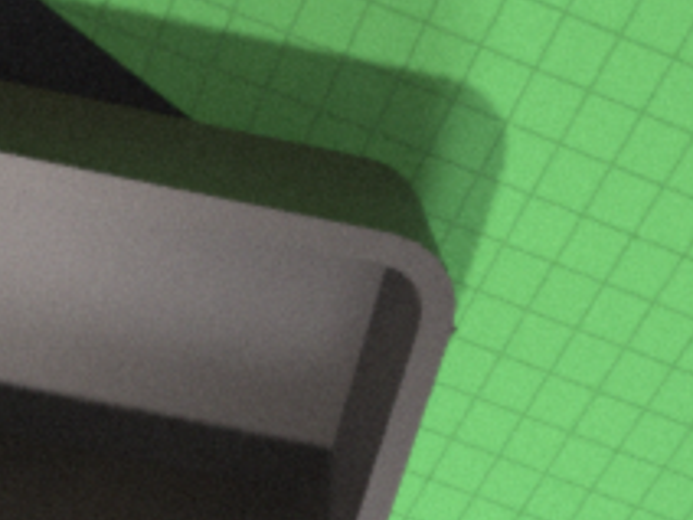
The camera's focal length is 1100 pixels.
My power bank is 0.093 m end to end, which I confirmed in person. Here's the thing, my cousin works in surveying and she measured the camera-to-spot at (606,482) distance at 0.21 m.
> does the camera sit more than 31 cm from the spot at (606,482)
No.
